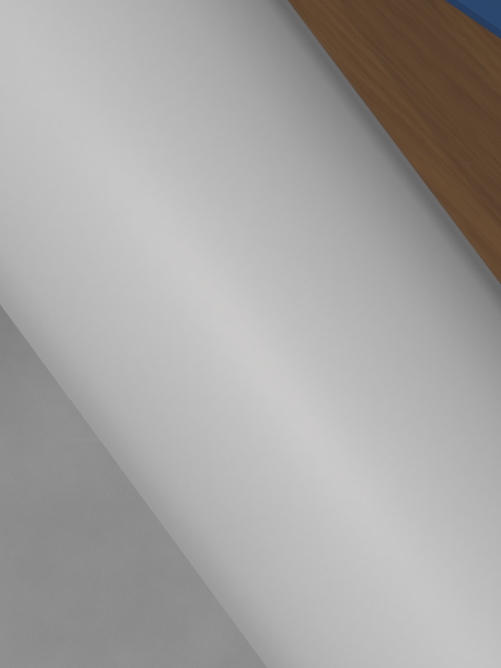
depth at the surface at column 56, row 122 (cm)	13.4
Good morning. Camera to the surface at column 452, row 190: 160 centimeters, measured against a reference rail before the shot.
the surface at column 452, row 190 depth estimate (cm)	160
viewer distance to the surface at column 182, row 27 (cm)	13.8
